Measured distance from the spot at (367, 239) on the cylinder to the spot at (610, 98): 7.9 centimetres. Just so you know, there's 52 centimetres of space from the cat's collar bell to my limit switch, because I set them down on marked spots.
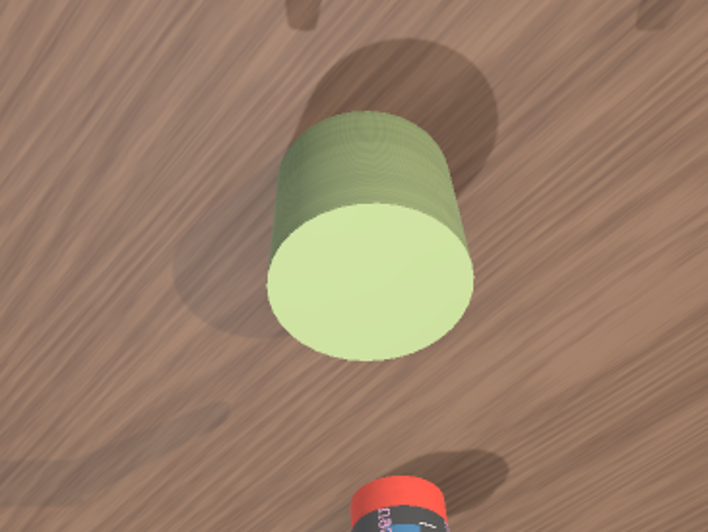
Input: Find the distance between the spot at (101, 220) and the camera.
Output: The scene depth at the spot at (101, 220) is 21.5 centimetres.
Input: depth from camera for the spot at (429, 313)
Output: Along the camera's viewing axis, the spot at (429, 313) is 18.3 centimetres out.
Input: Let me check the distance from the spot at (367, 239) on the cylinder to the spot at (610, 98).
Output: The direct distance between the spot at (367, 239) on the cylinder and the spot at (610, 98) works out to 7.9 centimetres.
